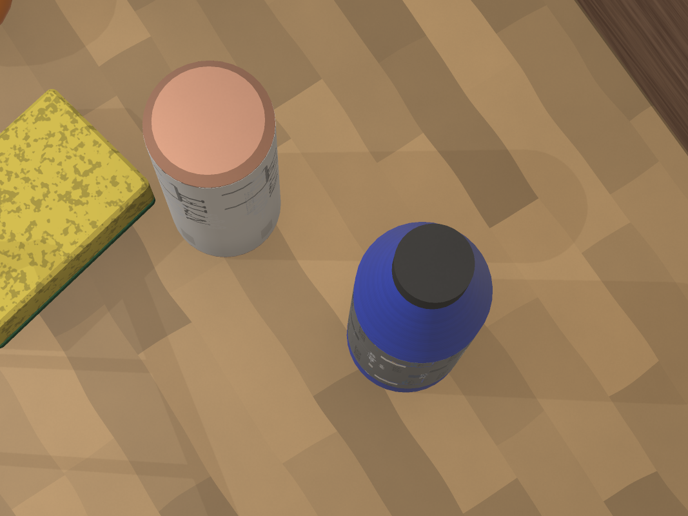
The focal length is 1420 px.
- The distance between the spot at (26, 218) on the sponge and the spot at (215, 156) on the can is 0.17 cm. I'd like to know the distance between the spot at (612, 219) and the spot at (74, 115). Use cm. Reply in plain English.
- ~26.4 cm
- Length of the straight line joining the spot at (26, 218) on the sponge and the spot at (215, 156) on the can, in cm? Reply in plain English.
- That 0.17 cm doesn't fit this picture. I'd estimate 13.8 cm.
